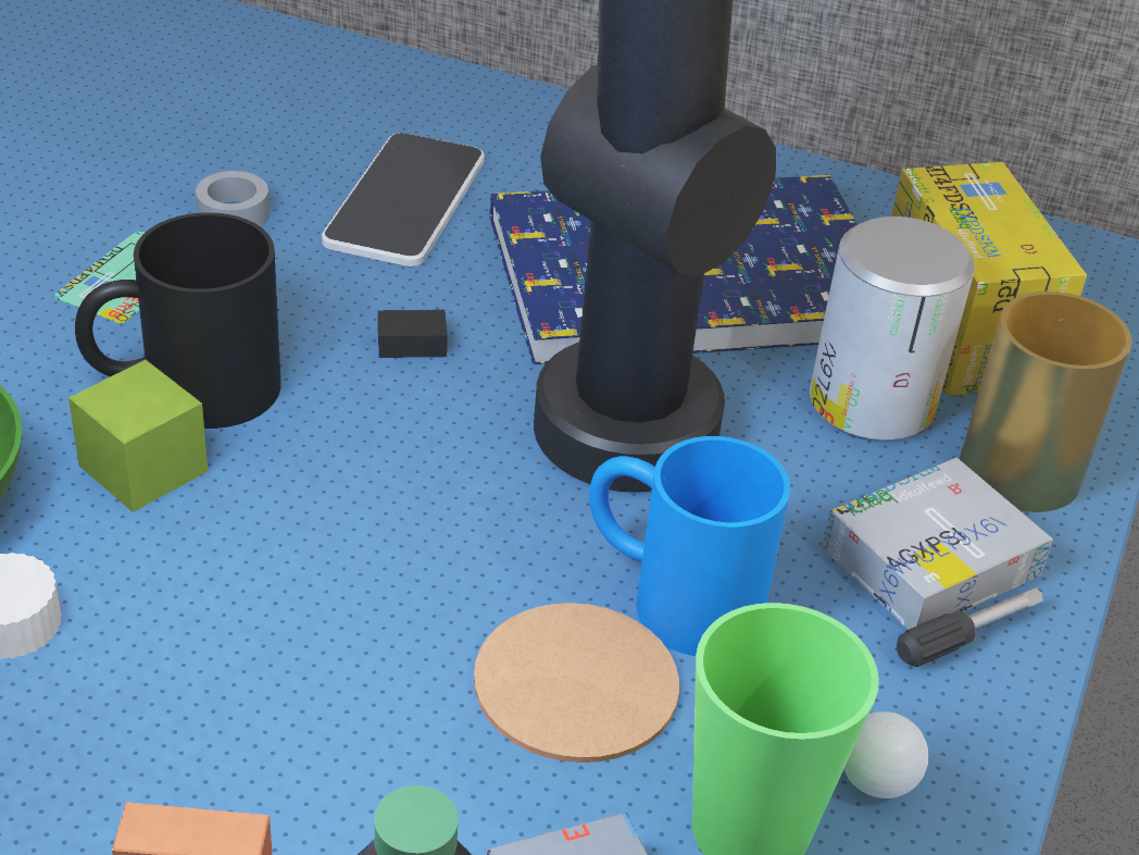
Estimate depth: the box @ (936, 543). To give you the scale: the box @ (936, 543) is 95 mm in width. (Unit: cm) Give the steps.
Actual span ≈ 9.5 cm (from the question)
Edges: (855, 578), (1017, 510)
Span in the image = √((1017 − 855)² + (578 − 510)²) = 176 px
Focal length ≈ 1770 px
Distance from the camera = focal length × actual span ÷ span in the image = 1770 × 9.5 ÷ 176 = 95.5 cm
